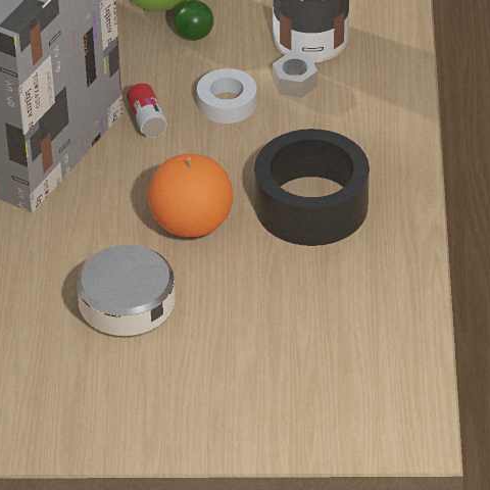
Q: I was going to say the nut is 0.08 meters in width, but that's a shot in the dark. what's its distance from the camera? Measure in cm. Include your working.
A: Real size ≈ 4.2 cm
Edges: (273, 75), (316, 75)
Size in the image = 316 − 273 = 43 px
Focal length ≈ 2490 px
Distance = focal length × real size ÷ size in the image = 2490 × 4.2 ÷ 43 = 243.2 cm
